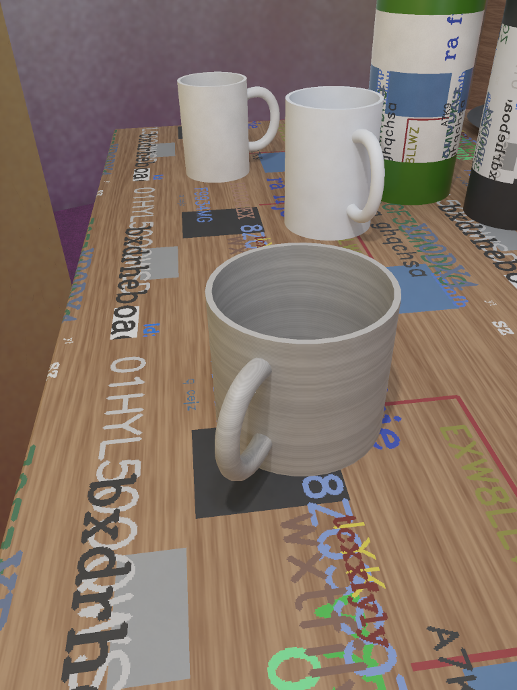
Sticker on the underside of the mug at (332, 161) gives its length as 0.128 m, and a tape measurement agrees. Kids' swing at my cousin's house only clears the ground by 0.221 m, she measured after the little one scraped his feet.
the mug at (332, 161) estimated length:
0.128 m
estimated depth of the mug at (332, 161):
0.43 m
